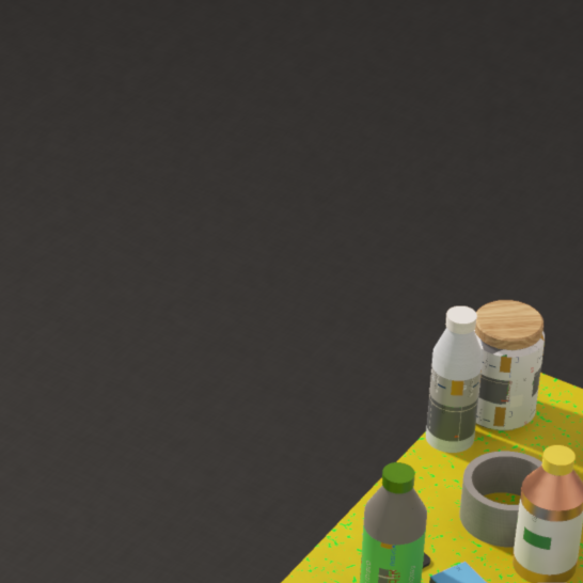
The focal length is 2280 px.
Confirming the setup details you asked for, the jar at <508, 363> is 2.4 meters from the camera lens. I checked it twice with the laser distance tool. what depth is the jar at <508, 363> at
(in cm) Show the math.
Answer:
Depth = 240.0 cm (your figure)
There's nothing to calculate: the depth is 240.0 cm.
